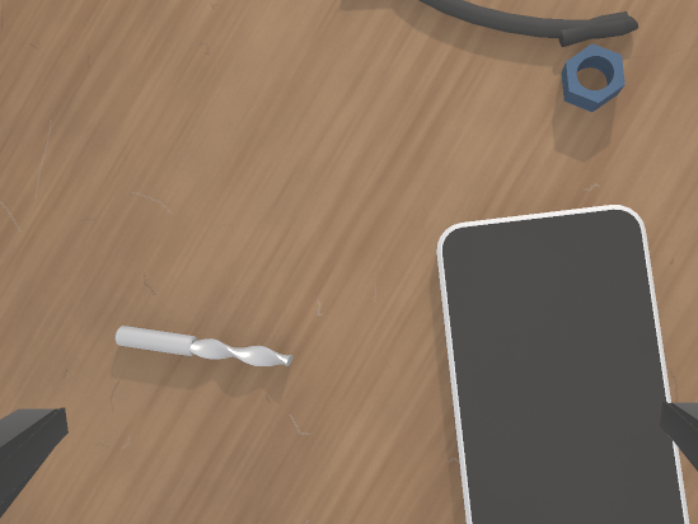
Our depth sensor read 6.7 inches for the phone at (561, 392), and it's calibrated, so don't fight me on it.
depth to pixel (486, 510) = 6.7 inches
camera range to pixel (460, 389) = 6.9 inches
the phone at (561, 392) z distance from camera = 6.7 inches
